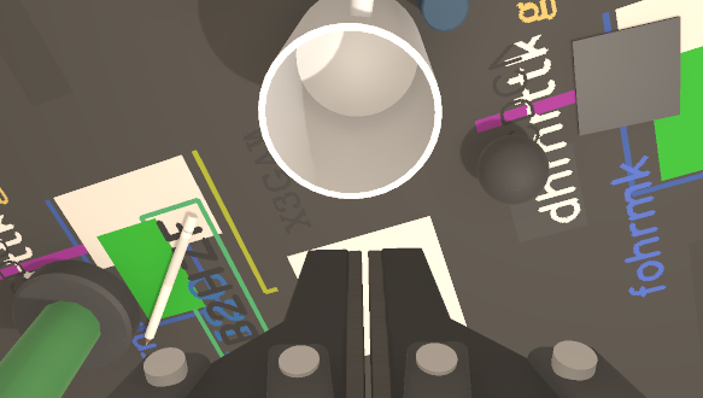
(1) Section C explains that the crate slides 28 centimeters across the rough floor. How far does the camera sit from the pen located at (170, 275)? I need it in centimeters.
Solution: The depth of the pen located at (170, 275) is 41.5 centimeters.
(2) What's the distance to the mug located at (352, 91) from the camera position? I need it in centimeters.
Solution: The mug located at (352, 91) has a depth from the camera of 35 centimeters.
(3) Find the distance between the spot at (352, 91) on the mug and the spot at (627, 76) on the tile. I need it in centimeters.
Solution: Taking depth into account, the spot at (352, 91) on the mug and the spot at (627, 76) on the tile are 16.5 centimeters apart.
